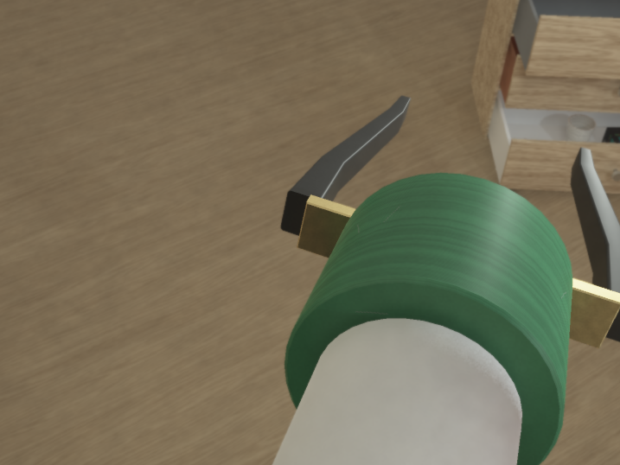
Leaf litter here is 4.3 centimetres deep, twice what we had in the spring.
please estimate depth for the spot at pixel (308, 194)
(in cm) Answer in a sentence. The camera is 29.7 centimetres from the spot at pixel (308, 194).
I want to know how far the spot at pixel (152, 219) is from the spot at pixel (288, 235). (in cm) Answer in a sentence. I get 33.7 centimetres.
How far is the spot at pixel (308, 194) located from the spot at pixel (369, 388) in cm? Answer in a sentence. The distance is about 11 centimetres.
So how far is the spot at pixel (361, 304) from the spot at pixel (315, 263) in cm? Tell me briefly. 177.4 centimetres
